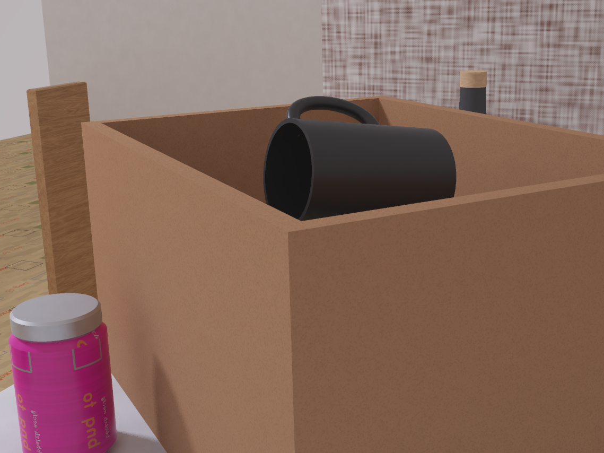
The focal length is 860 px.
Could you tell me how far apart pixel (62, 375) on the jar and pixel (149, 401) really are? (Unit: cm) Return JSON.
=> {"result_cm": 8.6}
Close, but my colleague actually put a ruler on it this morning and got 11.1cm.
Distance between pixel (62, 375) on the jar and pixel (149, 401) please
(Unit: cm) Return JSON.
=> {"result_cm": 11.1}
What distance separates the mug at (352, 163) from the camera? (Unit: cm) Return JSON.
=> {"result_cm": 70.4}
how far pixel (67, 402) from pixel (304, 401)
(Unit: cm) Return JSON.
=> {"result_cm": 32.2}
